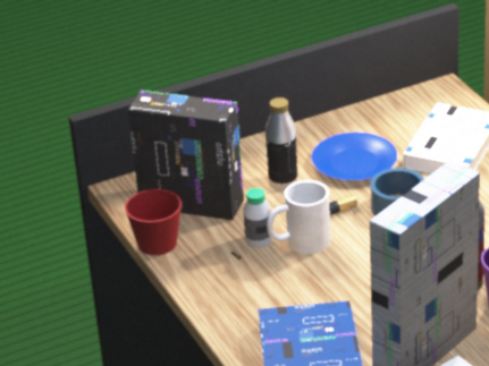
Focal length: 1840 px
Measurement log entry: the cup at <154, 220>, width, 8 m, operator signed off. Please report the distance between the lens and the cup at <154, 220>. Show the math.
8 m can't be right, so I'll go by the picture.
Physical span ≈ 7.8 cm
Edge pixels: (129, 222), (178, 222)
Apparent span = 178 - 129 = 49 px
Depth = focal length * physical span / apparent span = 1840 * 7.8 / 49 = 292.9 cm
